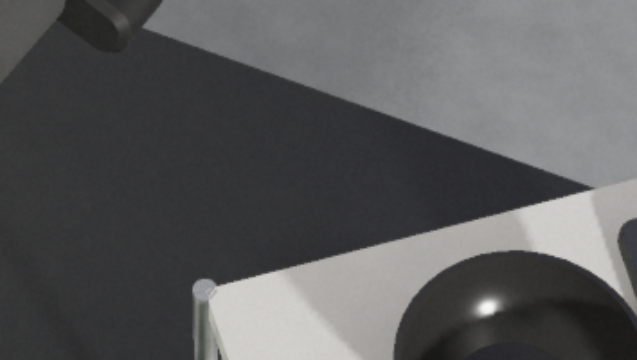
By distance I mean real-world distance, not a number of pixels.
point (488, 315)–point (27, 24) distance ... 10in.
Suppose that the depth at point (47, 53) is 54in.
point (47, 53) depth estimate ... 54in.
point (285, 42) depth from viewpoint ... 96.4in.
